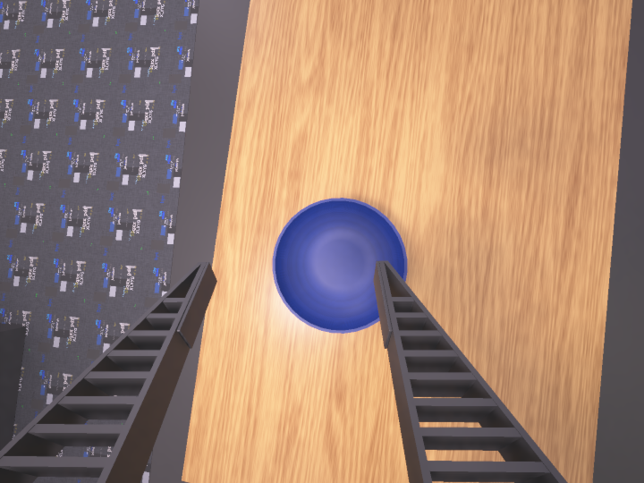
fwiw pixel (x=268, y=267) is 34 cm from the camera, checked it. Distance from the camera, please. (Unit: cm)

34 cm

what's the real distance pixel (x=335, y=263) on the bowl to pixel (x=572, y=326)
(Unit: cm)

26.1 cm

